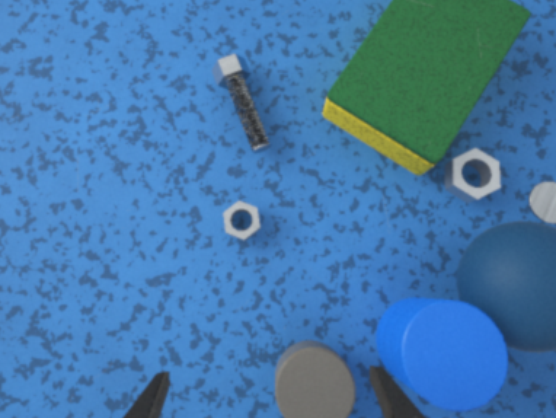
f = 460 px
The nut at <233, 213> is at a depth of 25.9 cm.
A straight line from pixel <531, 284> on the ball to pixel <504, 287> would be 1.1 cm long.
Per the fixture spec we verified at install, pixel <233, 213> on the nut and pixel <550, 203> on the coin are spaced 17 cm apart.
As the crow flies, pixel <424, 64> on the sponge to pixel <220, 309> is 16.4 cm.
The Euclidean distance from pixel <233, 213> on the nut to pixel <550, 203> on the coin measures 17 cm.
